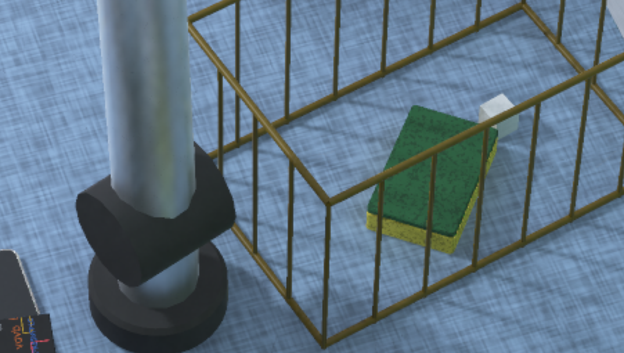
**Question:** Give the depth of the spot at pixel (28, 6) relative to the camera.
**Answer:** 2.81 meters

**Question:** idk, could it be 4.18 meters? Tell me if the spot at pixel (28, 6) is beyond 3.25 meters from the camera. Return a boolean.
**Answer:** False

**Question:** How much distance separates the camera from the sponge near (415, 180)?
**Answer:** 2.67 meters

